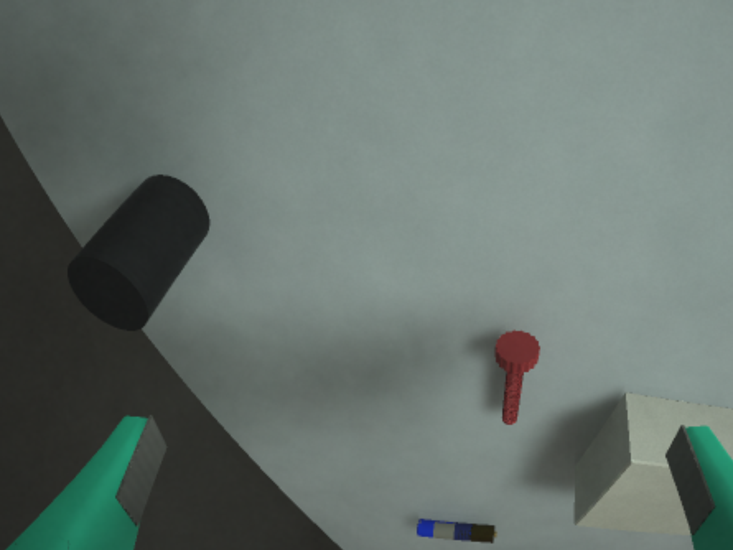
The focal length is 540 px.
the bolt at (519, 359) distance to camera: 16.2 cm.
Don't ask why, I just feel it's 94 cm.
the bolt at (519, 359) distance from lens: 16.2 cm.
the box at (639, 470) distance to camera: 15.9 cm.
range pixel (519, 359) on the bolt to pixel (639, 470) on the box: 6.1 cm.
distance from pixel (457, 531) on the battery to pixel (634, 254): 20.4 cm.
